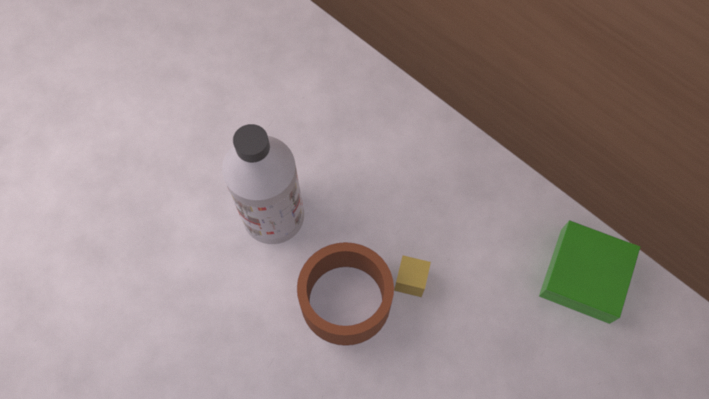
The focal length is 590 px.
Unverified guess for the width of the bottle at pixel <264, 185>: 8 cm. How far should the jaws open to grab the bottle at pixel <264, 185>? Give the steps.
Distance ≈ 54.0 cm
Endpoints: (231, 197), (296, 170)
Apparent size = √((296 − 231)² + (197 − 170)²) = 70 px
Real size = distance × apparent size ÷ focal length = 54.0 × 70 ÷ 590 = 6.4 cm
